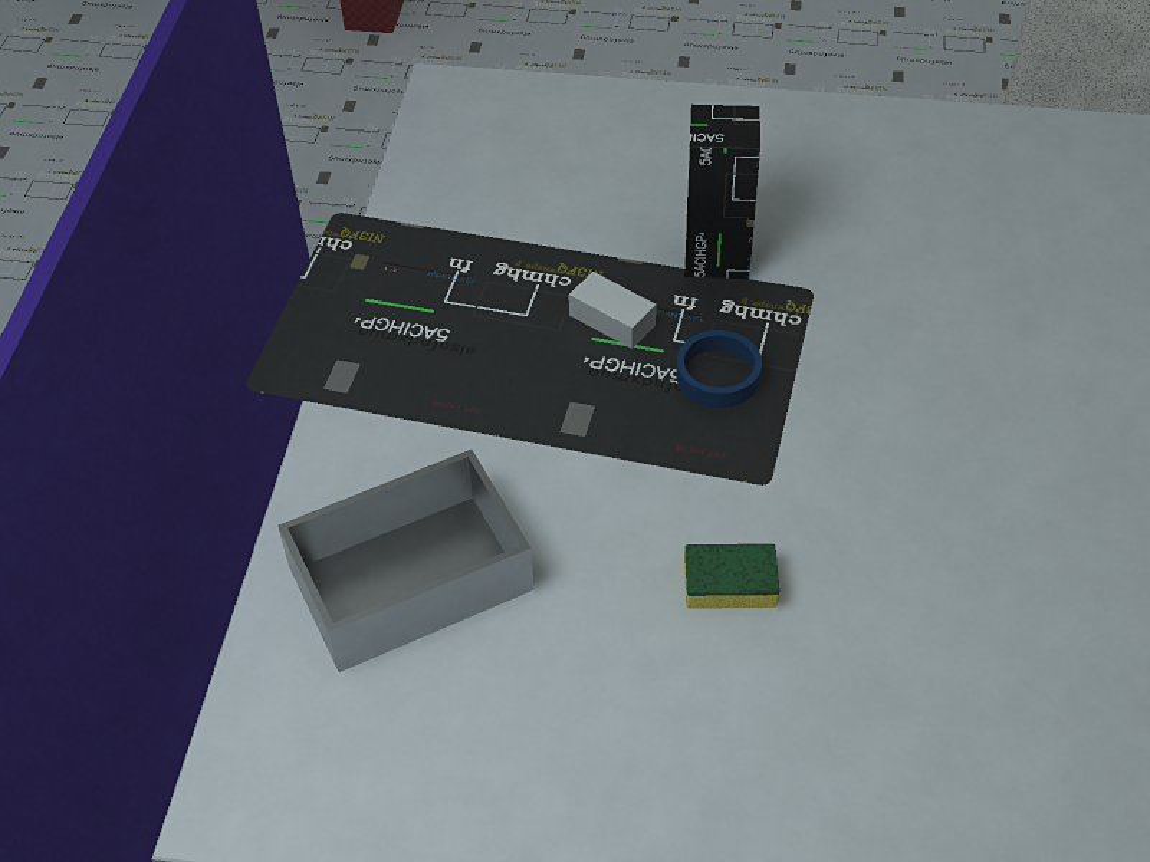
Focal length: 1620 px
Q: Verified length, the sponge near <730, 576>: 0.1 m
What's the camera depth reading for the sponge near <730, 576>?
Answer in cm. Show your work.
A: Physical size = 10.0 cm (from the question)
Opposite edges: (684, 576), (776, 575)
Size in pixels = √((776 − 684)² + (576 − 575)²) = 92 px
Distance from the camera = focal length × physical size ÷ size in pixels = 1620 × 10.0 ÷ 92 = 176.1 cm
